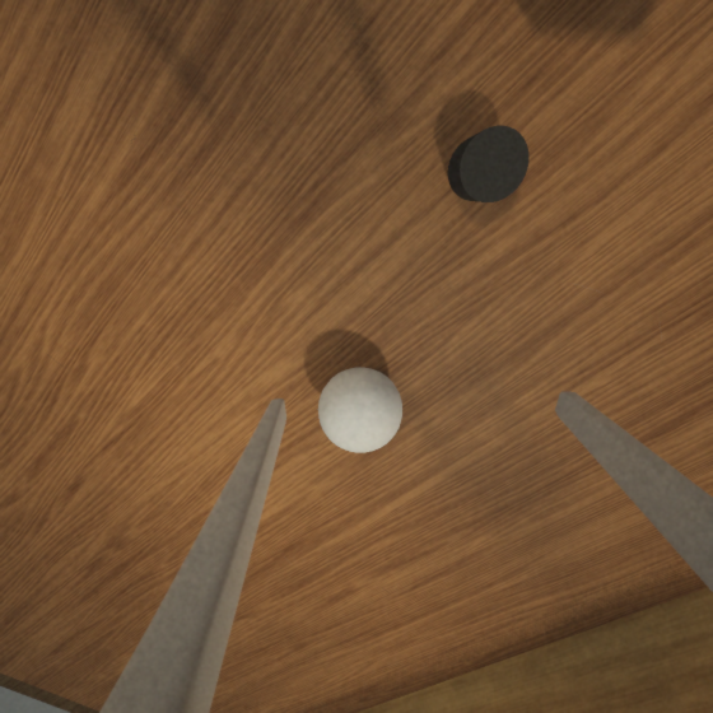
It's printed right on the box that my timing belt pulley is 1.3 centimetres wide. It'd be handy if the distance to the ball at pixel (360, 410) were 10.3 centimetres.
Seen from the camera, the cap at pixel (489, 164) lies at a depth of 16.2 centimetres.
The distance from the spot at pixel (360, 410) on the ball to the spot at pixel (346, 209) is 12 centimetres.
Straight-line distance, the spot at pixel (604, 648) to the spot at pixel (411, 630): 22.5 centimetres.
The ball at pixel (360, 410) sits 20.1 centimetres from the camera.
